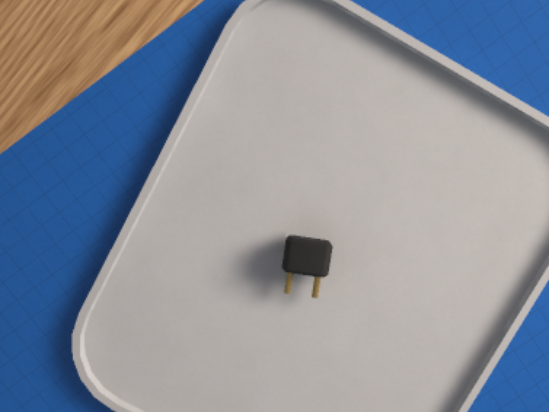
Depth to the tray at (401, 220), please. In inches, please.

14.7 in

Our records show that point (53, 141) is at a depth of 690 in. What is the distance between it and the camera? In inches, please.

Roughly 15.1 in. The 690 in figure must have the wrong number or unit.

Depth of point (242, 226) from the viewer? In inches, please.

14.9 in

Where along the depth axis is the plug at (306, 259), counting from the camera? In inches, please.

14 in

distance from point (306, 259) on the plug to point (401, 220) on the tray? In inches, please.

2.9 in

